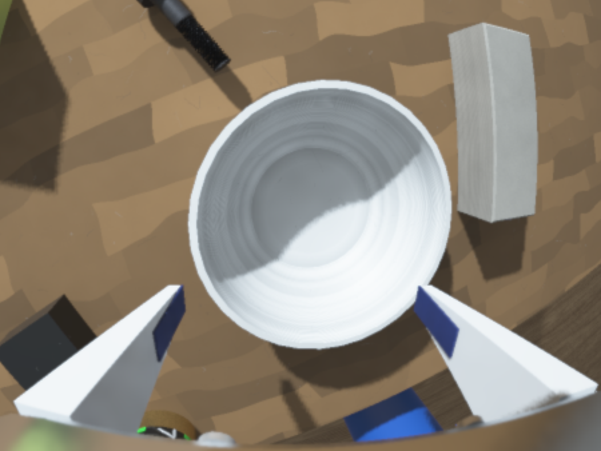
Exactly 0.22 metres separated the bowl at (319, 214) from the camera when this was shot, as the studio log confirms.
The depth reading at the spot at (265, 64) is 0.19 metres.
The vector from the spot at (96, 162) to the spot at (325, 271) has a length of 0.16 metres.
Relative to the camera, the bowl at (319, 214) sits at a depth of 0.22 metres.
